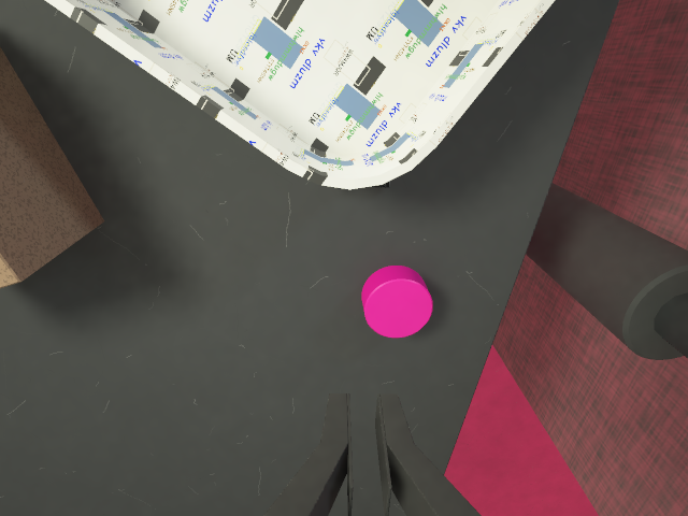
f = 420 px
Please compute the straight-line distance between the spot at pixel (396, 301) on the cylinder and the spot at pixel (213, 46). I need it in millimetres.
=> My estimate is 203 mm.
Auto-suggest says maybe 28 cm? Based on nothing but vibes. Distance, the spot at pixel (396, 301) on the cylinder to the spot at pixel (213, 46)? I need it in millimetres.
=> It comes to 203 mm.
